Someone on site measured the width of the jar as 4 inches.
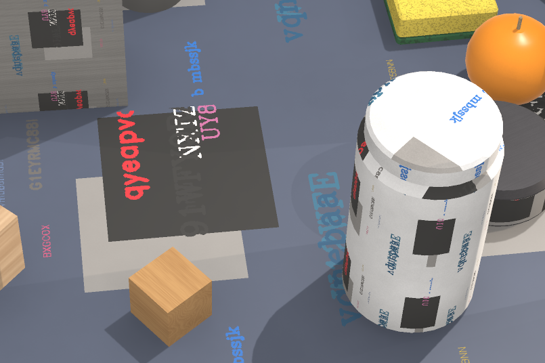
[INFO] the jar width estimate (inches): 4
